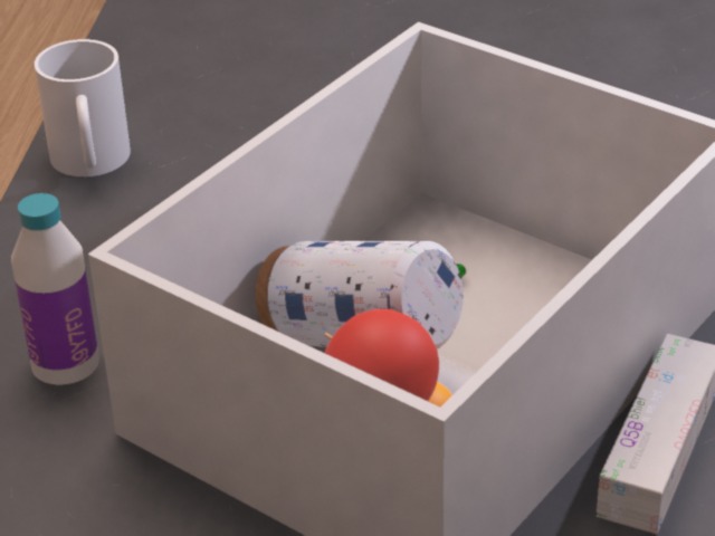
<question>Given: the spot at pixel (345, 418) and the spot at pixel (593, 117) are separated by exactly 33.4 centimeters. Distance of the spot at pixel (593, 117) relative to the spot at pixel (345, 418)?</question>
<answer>33.4 centimeters.</answer>
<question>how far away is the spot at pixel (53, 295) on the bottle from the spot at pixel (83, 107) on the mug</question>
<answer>23.1 centimeters.</answer>
